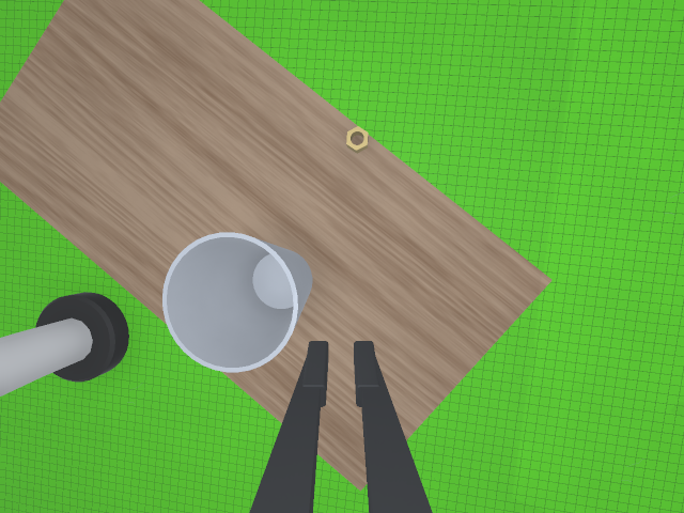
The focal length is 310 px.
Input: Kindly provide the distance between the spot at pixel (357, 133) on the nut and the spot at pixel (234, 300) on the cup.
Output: 7.4in
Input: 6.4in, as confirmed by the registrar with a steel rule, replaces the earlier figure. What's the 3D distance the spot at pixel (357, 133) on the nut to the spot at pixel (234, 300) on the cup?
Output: 6.4in
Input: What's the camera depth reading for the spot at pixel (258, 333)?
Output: 8.4in
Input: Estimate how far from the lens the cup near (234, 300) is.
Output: 9.2in
